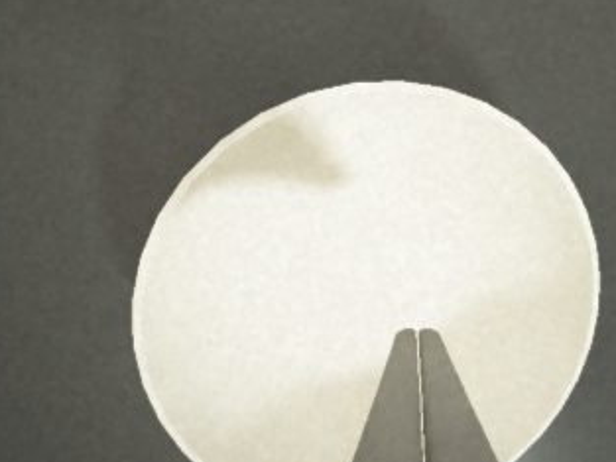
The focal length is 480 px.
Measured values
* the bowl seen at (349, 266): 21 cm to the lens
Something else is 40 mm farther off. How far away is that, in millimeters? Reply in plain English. It works out to 250 mm.
